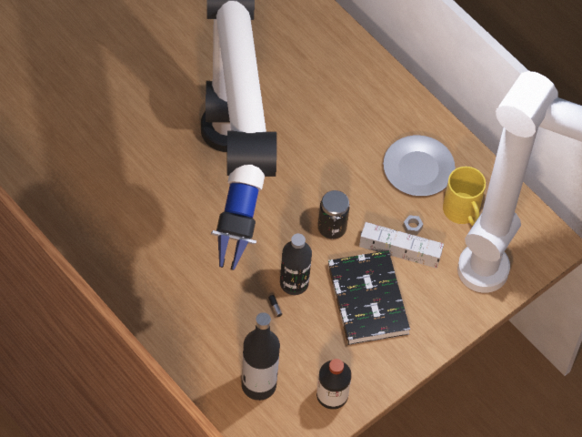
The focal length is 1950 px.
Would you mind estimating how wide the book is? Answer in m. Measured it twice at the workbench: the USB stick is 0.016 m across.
0.14 m wide.
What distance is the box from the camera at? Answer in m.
Maybe 4.34 m.
